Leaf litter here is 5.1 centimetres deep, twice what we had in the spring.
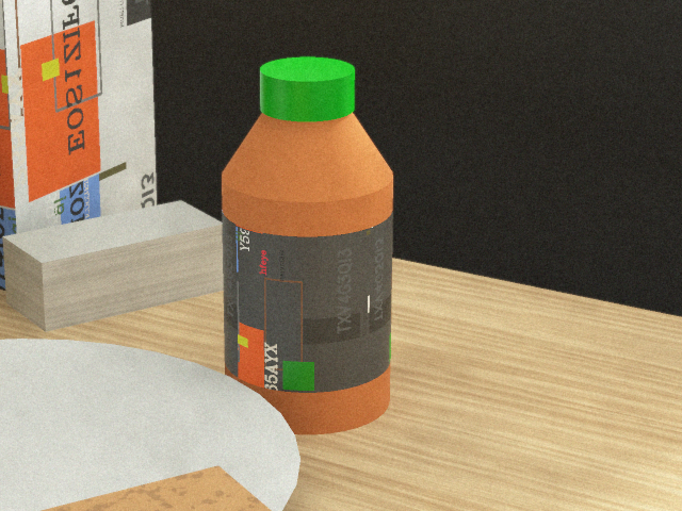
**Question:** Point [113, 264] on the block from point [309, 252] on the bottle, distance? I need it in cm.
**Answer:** Around 13.2 centimetres

